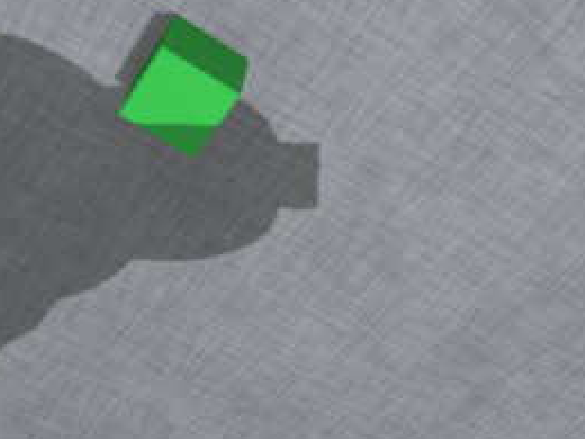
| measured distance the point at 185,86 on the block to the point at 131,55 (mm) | 27 |
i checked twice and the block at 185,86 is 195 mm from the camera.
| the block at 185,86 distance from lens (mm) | 195 |
